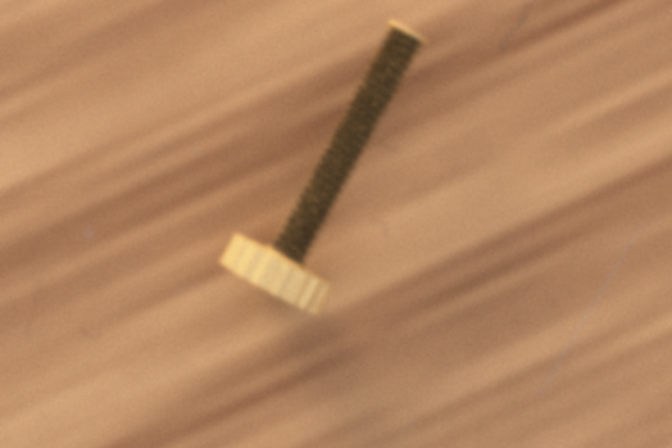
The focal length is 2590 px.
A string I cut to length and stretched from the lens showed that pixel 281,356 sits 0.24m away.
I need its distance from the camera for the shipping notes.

0.24m

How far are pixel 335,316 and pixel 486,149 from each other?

approx. 0.02m

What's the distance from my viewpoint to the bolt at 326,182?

approx. 0.23m

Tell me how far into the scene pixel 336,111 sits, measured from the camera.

approx. 0.24m

